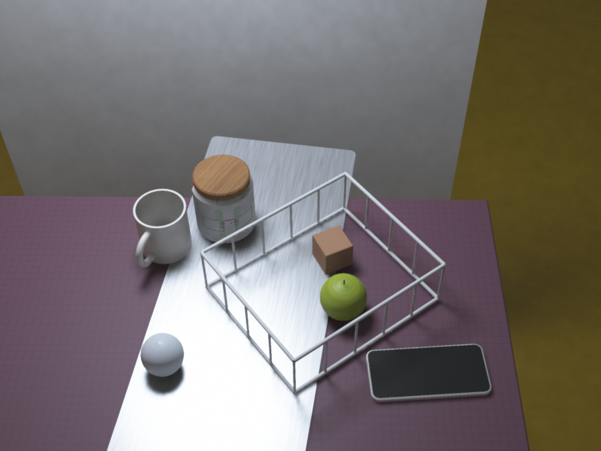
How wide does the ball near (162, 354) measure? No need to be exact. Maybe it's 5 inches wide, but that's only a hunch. 2 inches
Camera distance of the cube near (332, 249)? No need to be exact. 47 inches
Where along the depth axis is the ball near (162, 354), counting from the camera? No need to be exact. 43 inches
